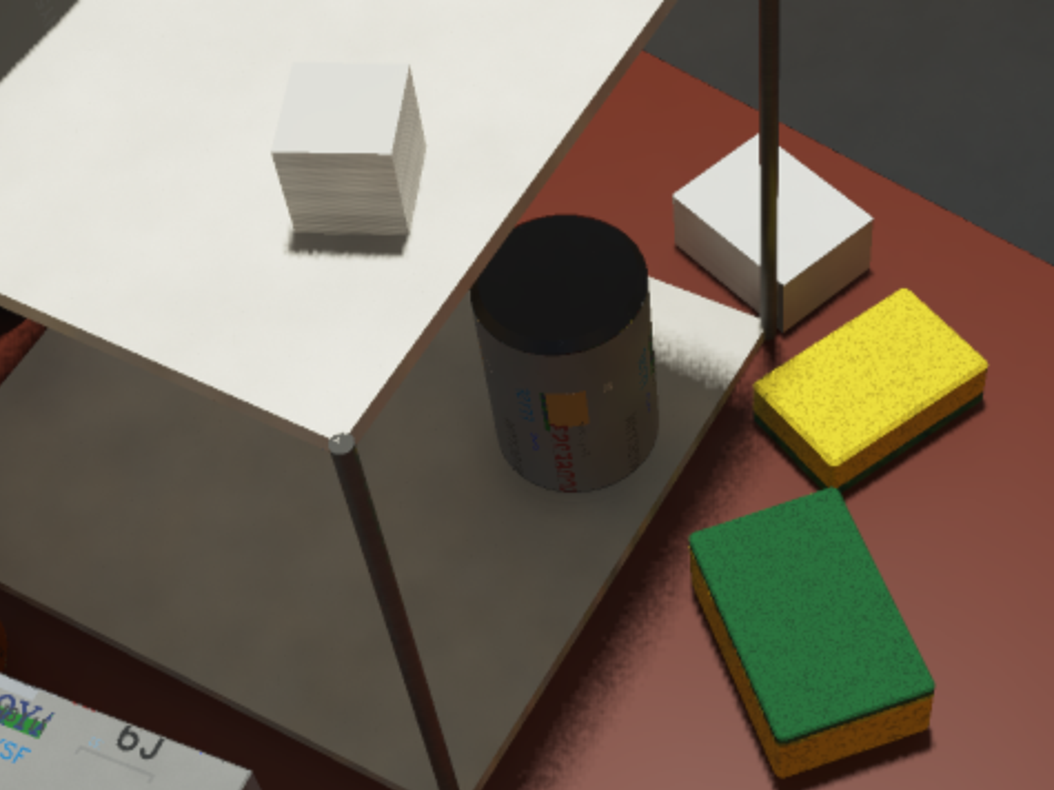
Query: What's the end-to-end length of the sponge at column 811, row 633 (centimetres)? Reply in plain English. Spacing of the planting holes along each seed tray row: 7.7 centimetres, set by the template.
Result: It comes to about 10.9 centimetres.
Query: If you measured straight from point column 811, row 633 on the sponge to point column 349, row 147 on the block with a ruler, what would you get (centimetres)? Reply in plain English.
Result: 31.2 centimetres
